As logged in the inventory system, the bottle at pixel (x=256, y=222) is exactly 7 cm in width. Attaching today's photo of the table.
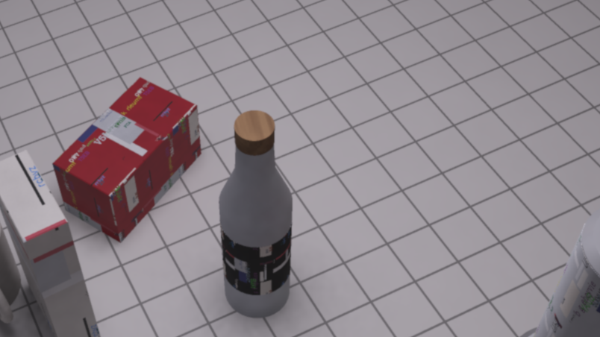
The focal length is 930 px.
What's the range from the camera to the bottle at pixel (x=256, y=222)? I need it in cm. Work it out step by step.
Real size = 7.0 cm (given)
Opposite edges: (219, 214), (292, 214)
Apparent size = 292 - 219 = 73 px
Depth = focal length * real size / apparent size = 930 * 7.0 / 73 = 89.2 cm
